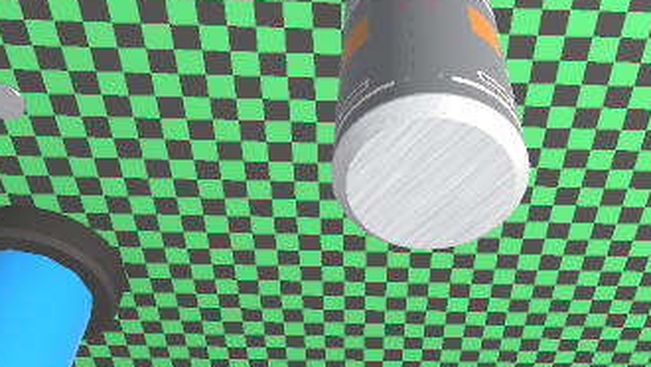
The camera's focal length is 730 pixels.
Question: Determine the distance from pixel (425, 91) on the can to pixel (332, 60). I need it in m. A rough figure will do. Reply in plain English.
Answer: The Euclidean distance from pixel (425, 91) on the can to pixel (332, 60) measures 0.15 m.

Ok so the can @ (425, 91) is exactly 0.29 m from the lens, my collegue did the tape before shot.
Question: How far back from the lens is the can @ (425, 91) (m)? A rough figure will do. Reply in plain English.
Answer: Relative to the camera, the can @ (425, 91) sits at a depth of 0.29 m.

